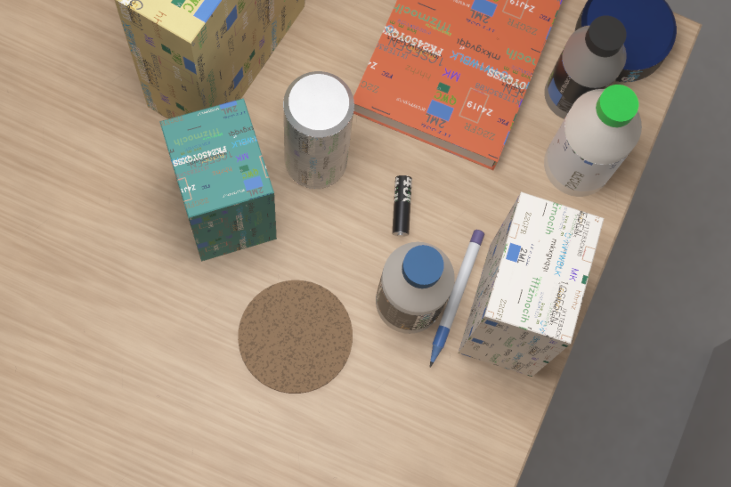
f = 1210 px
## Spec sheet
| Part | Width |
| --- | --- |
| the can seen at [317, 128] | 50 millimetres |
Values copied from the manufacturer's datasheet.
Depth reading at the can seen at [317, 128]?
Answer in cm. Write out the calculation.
Real span ~ 5.0 cm (your figure)
Edge pixels: (284, 129), (351, 129)
Span in pixels = 351 - 284 = 67 px
Depth = focal length * real span / span in pixels = 1210 * 5.0 / 67 = 90.3 cm
